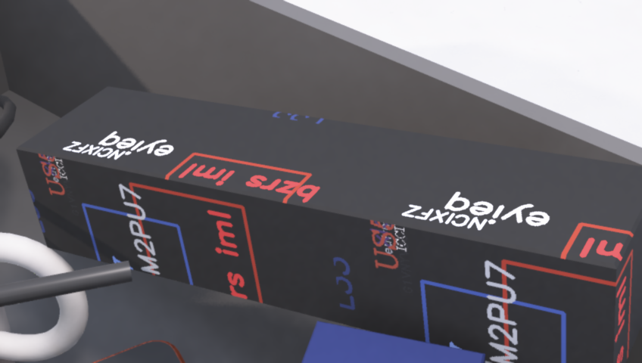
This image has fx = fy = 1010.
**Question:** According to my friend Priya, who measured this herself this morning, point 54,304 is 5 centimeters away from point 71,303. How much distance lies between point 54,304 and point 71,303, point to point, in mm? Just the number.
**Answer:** 50

